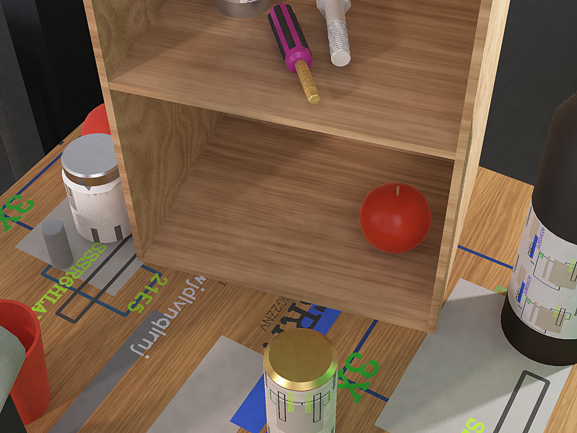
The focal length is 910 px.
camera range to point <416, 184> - 93 cm.
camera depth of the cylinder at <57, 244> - 84 cm.
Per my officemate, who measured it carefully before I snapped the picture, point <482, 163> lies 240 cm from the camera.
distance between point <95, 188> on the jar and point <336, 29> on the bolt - 29 cm.
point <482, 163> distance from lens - 240 cm.
